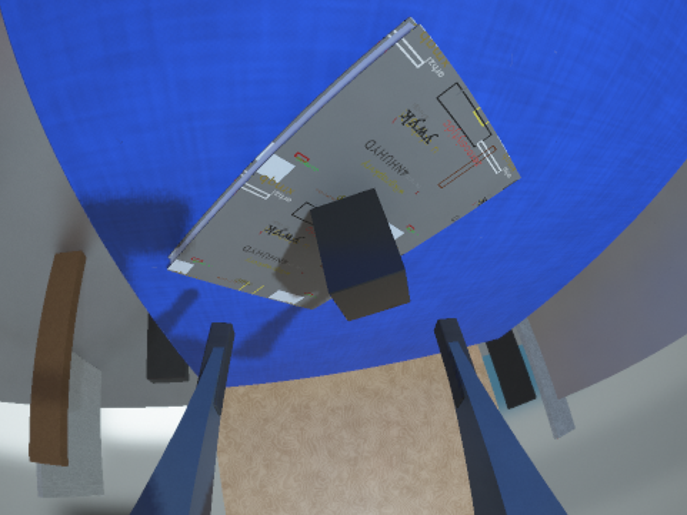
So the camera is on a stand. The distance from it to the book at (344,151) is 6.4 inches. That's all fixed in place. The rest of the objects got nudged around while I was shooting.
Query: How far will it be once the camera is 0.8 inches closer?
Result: 5.6 inches
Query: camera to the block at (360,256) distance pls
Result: 6.7 inches
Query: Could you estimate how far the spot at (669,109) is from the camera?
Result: 7.3 inches
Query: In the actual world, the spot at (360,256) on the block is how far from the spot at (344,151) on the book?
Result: 2 inches
